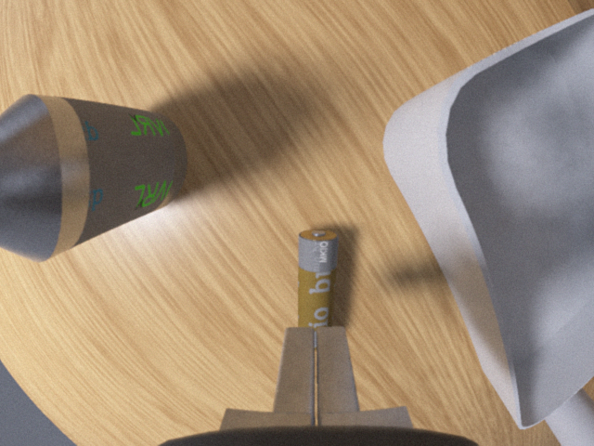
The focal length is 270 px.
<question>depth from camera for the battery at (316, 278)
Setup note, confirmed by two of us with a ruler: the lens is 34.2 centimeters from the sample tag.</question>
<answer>13.4 centimeters</answer>
